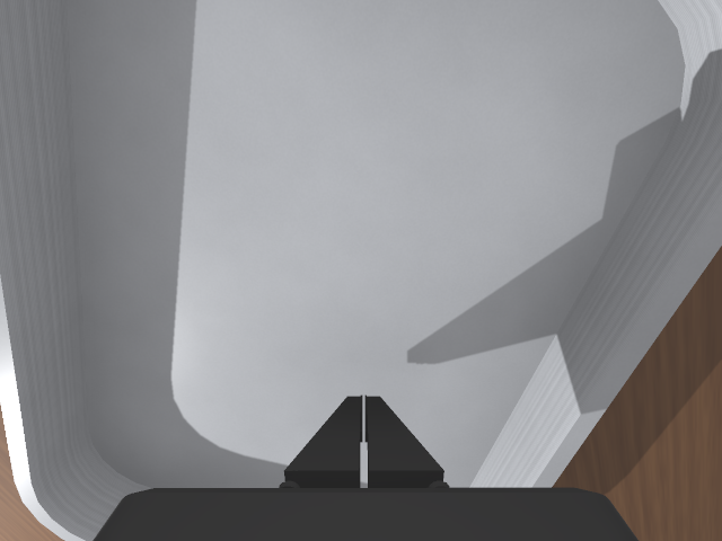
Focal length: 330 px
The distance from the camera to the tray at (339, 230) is 11.4cm.
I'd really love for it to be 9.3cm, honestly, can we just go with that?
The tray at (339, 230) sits 11.4cm from the camera.
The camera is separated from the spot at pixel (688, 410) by 14cm.
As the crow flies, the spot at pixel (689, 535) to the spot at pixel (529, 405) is 13.6cm.
